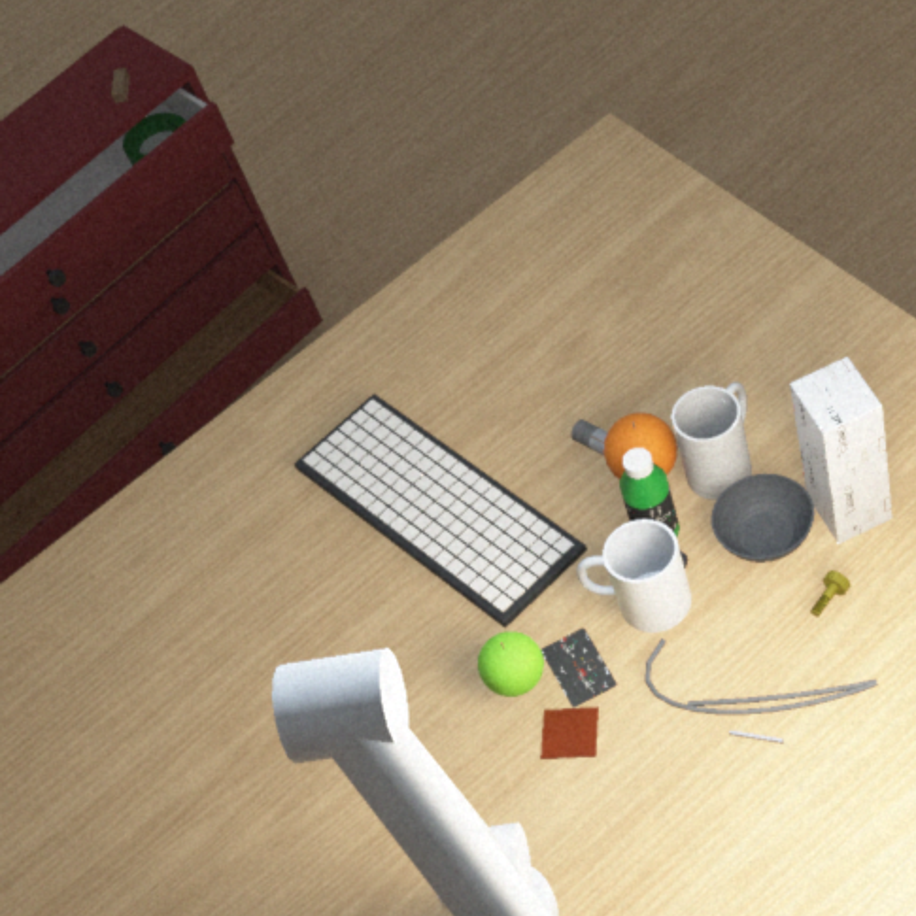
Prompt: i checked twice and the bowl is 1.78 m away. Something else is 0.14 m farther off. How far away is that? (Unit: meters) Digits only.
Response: 1.92

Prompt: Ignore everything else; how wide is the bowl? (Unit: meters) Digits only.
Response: 0.09

